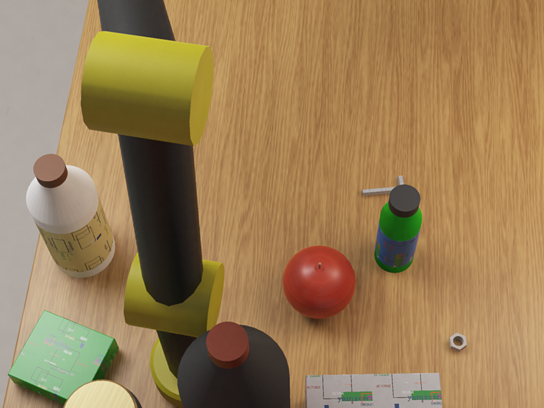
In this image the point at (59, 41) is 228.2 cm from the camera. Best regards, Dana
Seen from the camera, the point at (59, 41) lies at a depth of 228.2 cm.
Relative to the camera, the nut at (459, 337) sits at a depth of 115.9 cm.
